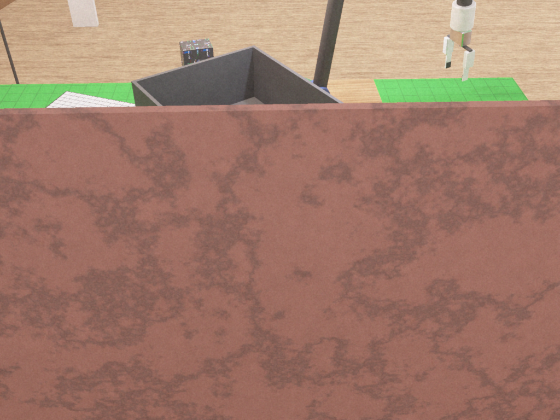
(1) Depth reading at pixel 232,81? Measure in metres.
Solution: Around 1.83 m.
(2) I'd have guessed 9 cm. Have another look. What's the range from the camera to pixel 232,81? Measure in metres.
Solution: Around 1.83 m.
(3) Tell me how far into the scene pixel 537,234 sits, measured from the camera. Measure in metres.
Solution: Around 1.23 m.
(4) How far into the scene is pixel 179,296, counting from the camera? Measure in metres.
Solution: Around 1.31 m.
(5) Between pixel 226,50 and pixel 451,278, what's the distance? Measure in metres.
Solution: Around 2.61 m.
